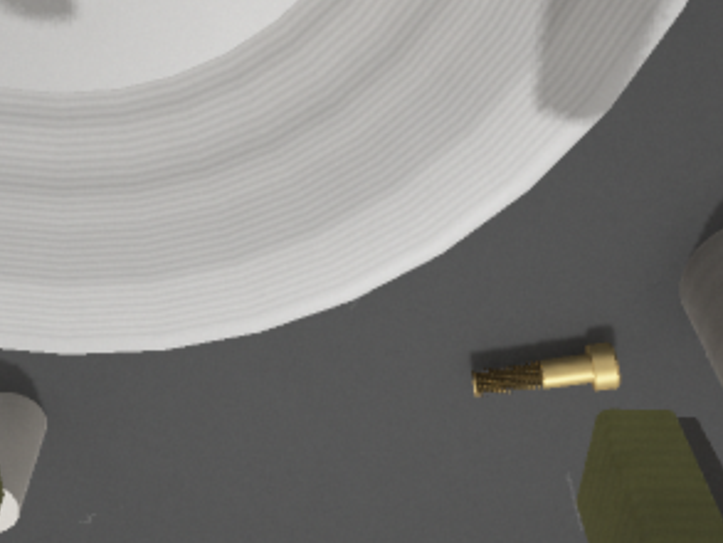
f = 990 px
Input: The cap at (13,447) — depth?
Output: The camera is 20.1 centimetres from the cap at (13,447).
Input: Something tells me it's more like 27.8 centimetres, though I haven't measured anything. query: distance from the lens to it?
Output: Looks like 20.1 centimetres.
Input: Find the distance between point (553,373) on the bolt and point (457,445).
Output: Close to 3.3 centimetres.
